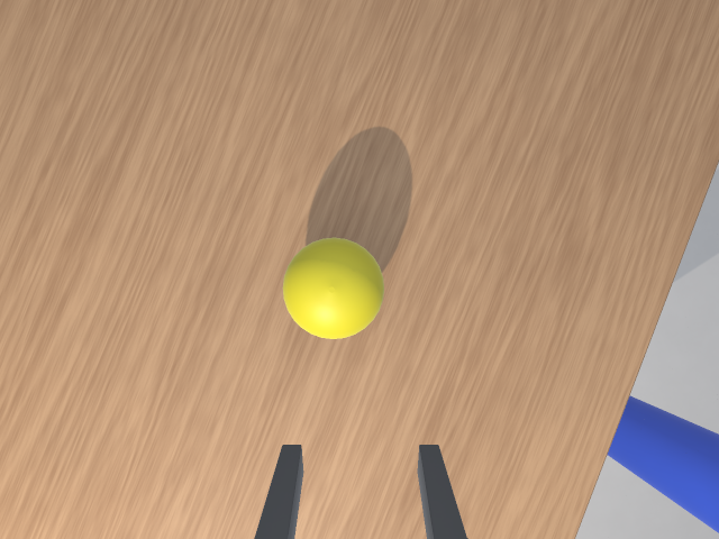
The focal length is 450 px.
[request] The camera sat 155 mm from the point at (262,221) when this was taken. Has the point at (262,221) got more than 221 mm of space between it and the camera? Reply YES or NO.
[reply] NO
